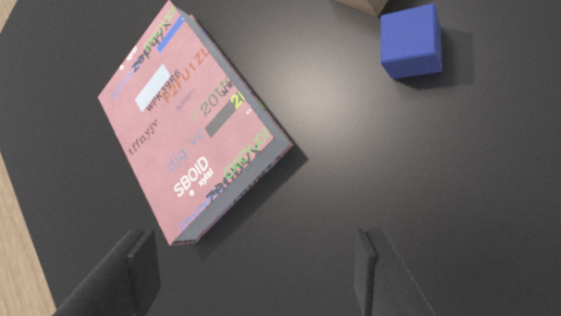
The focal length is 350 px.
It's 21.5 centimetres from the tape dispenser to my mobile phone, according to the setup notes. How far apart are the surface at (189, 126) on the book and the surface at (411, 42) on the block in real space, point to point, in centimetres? ~16.9cm
